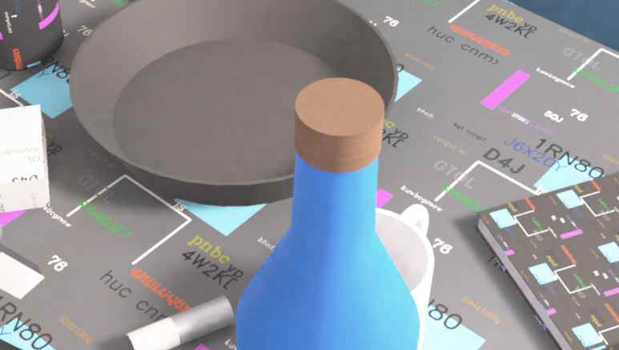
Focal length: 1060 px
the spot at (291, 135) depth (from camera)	786 mm
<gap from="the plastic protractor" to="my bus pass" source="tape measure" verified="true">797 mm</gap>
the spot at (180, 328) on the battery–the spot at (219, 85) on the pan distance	248 mm
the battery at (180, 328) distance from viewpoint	640 mm
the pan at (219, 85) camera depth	826 mm
